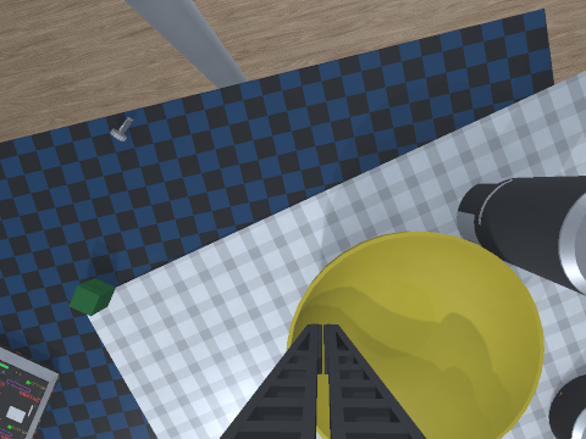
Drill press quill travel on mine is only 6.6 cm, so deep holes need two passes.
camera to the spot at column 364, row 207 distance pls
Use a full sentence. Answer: The camera sees the spot at column 364, row 207 at a depth of 26.3 cm.
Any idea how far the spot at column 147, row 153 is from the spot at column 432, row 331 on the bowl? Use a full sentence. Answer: The direct distance between the spot at column 432, row 331 on the bowl and the spot at column 147, row 153 works out to 30.5 cm.
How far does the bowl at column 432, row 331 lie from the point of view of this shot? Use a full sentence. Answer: The bowl at column 432, row 331 sits 26.6 cm from the camera.
